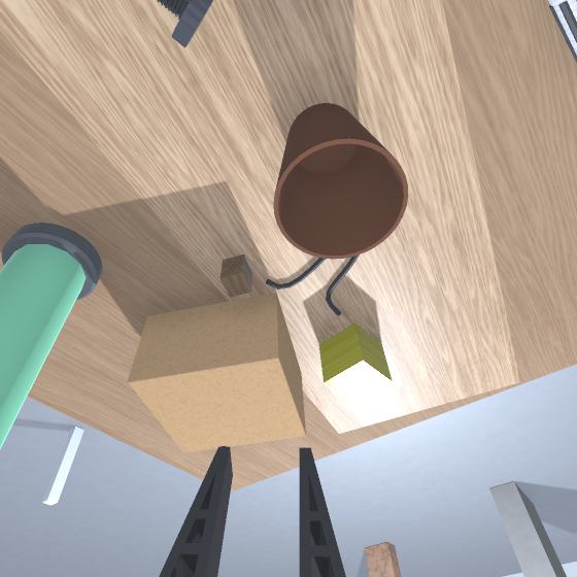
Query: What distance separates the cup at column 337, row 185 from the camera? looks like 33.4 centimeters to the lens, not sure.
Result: Roughly 35.7 centimeters.
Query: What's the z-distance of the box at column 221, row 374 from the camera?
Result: Roughly 41.4 centimeters.
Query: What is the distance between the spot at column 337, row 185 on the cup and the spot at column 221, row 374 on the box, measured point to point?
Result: Roughly 21.7 centimeters.
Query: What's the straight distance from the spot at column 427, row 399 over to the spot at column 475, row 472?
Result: Roughly 195.7 centimeters.
